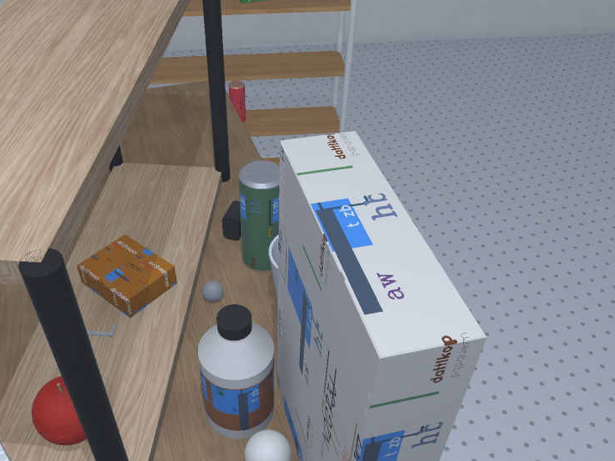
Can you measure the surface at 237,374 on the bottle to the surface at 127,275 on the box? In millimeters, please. approximately 225 mm
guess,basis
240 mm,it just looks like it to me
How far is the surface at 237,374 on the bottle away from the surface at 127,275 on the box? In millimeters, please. approximately 225 mm
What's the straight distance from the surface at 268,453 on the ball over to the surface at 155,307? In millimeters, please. approximately 233 mm
